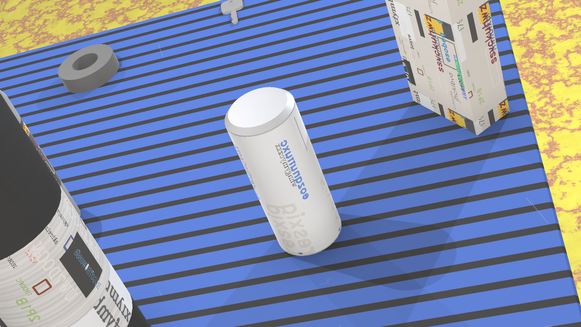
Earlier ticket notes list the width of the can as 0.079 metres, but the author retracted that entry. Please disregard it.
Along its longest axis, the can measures 0.139 metres.
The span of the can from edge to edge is 0.052 metres.
